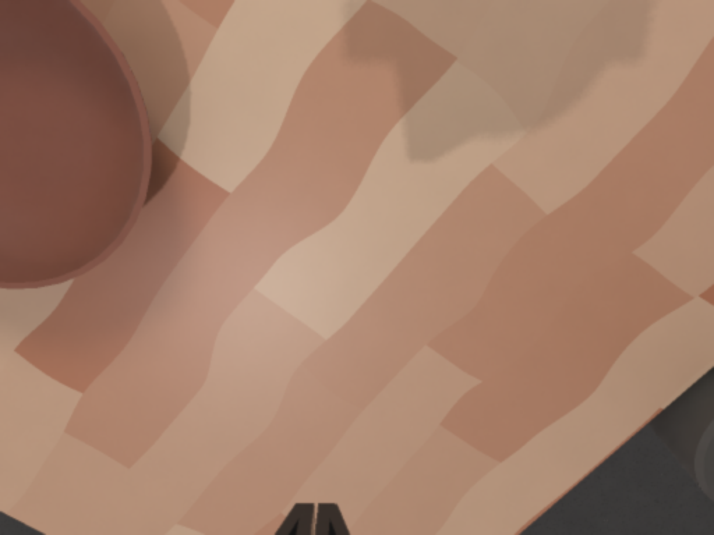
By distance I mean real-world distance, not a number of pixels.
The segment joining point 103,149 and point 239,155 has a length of 2.5 inches.
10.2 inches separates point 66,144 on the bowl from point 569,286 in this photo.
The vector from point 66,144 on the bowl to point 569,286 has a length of 10.2 inches.
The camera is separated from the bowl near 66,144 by 9.7 inches.
